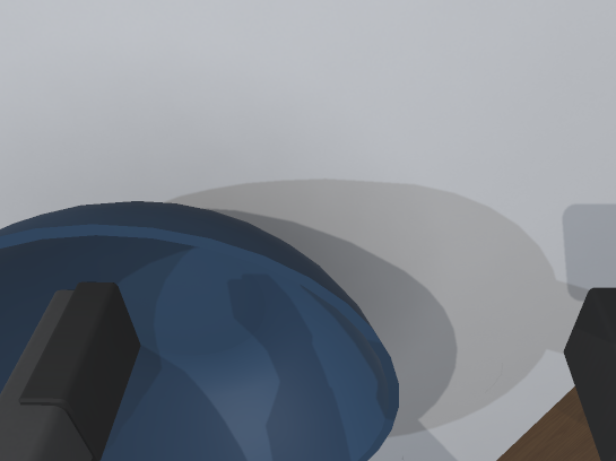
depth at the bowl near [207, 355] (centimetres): 21.2
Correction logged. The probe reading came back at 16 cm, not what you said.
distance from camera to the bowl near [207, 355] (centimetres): 16
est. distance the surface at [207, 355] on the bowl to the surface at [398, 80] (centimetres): 9.4
